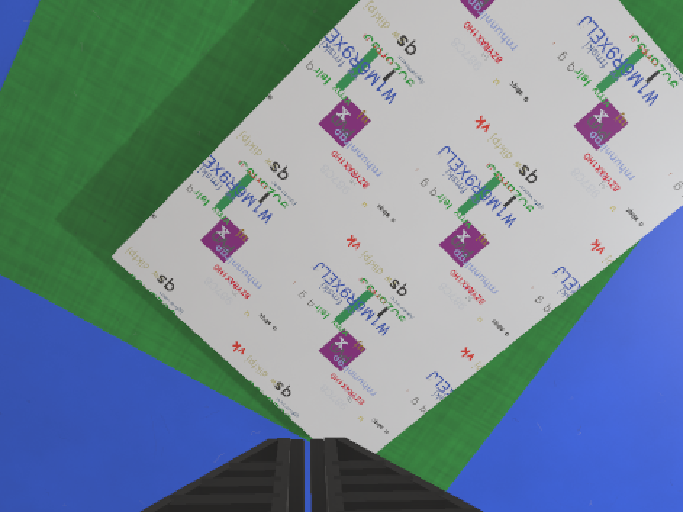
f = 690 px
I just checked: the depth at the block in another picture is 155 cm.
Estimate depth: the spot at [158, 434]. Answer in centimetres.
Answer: 38.3 cm
